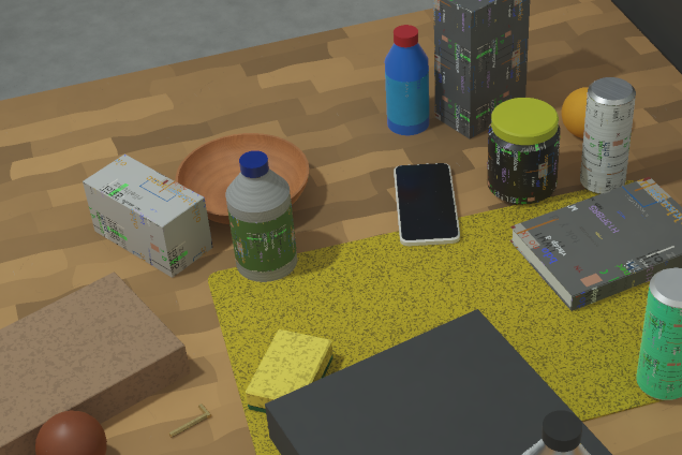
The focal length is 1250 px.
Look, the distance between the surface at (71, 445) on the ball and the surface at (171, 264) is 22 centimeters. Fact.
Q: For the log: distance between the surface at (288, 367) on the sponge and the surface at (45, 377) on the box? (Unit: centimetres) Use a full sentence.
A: The direct distance between the surface at (288, 367) on the sponge and the surface at (45, 377) on the box works out to 18.1 centimeters.
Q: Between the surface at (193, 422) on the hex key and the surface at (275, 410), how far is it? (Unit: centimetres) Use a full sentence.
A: The segment joining the surface at (193, 422) on the hex key and the surface at (275, 410) has a length of 7.8 centimeters.
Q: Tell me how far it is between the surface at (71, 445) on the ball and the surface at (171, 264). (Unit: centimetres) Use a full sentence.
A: A string stretched from the surface at (71, 445) on the ball to the surface at (171, 264) would measure 22 centimeters.
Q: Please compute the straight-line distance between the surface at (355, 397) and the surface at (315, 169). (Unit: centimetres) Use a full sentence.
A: Between the surface at (355, 397) and the surface at (315, 169), the distance is 32.3 centimeters.
